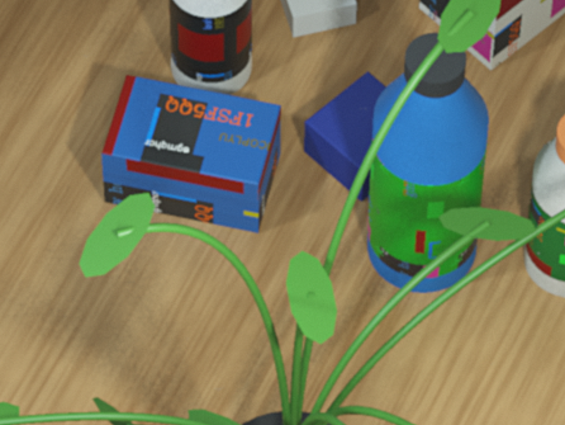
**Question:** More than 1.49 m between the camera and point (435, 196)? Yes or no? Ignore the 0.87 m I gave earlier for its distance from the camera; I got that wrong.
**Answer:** yes

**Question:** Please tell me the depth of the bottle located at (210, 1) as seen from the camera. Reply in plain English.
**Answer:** I'd say 1.91 m.

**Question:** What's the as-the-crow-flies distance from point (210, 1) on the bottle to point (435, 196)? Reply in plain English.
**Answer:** It comes to 0.17 m.

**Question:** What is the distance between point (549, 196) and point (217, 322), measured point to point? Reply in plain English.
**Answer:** It's about 0.19 m.

